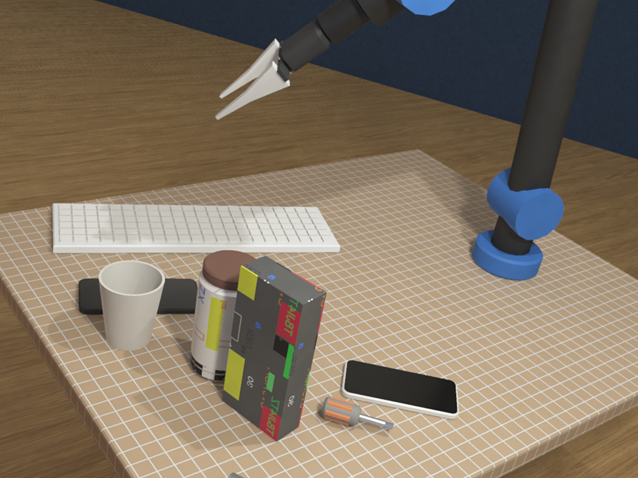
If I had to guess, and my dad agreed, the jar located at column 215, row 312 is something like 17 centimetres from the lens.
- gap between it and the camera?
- Approximately 90 centimetres.
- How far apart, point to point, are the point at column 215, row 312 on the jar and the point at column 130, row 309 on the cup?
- Approximately 11.1 centimetres.
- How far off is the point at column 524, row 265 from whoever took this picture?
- Approximately 127.7 centimetres.
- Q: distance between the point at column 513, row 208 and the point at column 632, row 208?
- Approximately 223.3 centimetres.
